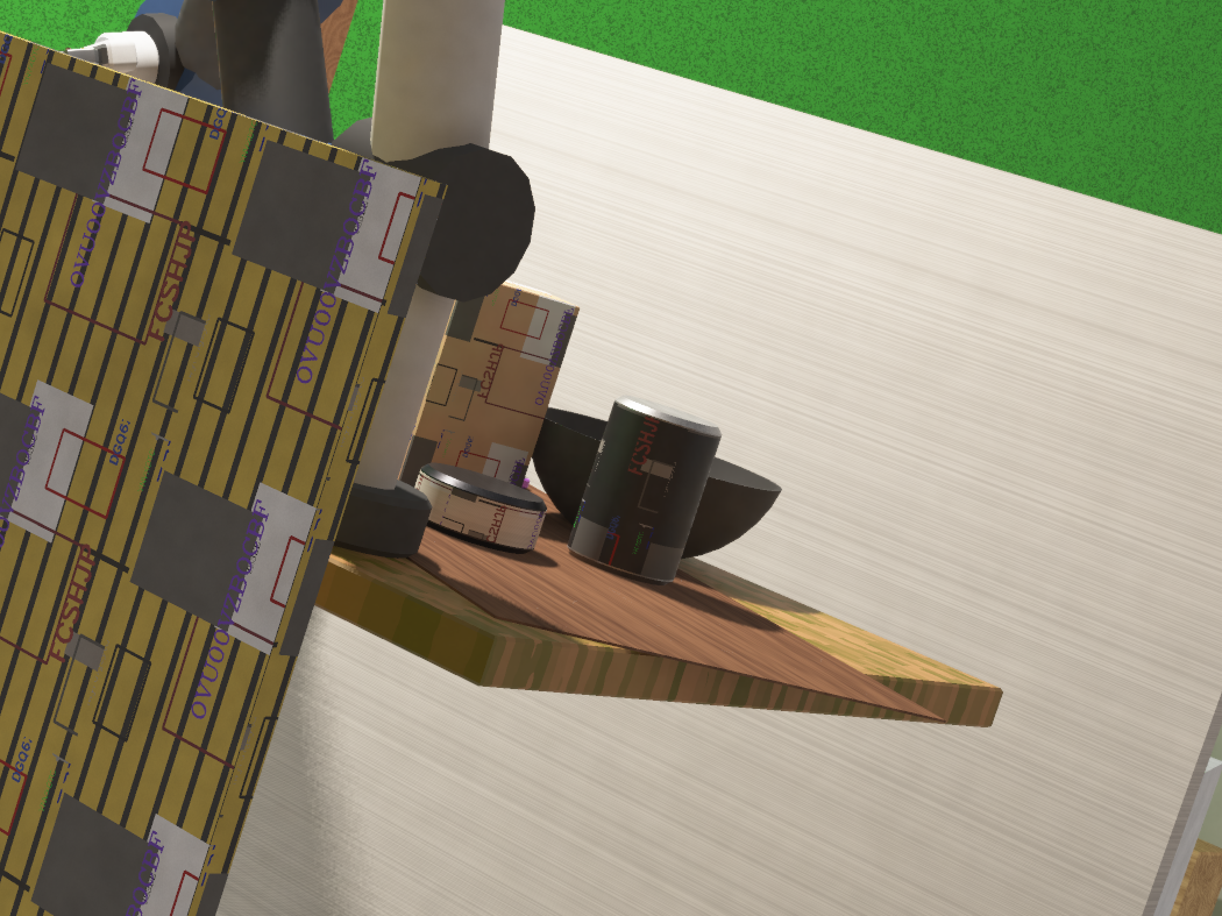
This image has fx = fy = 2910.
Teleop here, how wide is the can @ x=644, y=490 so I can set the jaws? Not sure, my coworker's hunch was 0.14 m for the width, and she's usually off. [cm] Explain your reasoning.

Depth ≈ 190.2 cm
Opposite edges: (591, 473), (696, 508)
Span in pixels = √((696 − 591)² + (508 − 473)²) = 111 px
Real span = depth × span in pixels / focal length = 190.2 × 111 / 2910 = 7.3 cm
